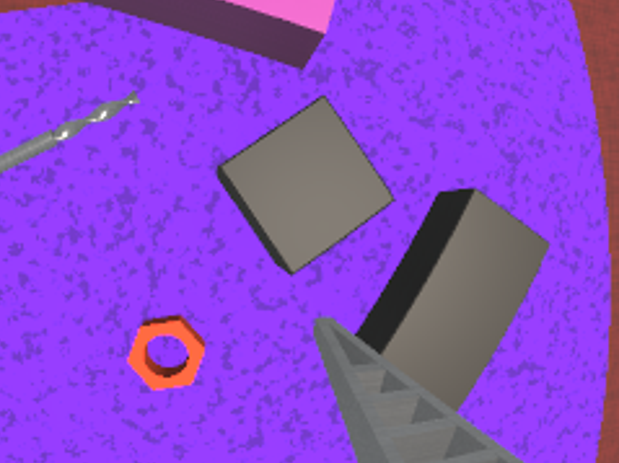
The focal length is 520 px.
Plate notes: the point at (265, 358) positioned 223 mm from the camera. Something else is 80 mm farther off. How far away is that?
303 mm
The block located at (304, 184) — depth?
177 mm
